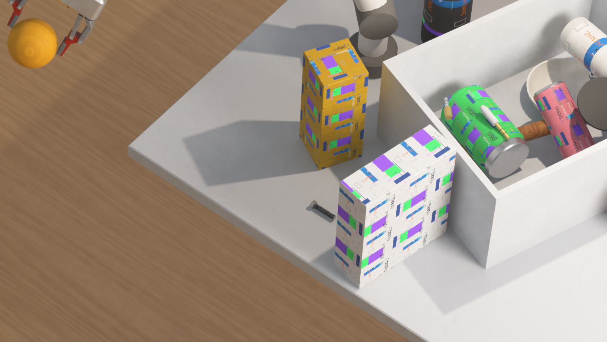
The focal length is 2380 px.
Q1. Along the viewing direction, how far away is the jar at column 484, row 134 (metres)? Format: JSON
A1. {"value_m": 3.59}

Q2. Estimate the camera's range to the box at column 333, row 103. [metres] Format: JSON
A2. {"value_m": 3.52}

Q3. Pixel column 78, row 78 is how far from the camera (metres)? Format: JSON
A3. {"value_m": 4.88}

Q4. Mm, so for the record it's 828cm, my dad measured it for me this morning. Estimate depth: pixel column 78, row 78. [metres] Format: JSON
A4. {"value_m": 8.28}

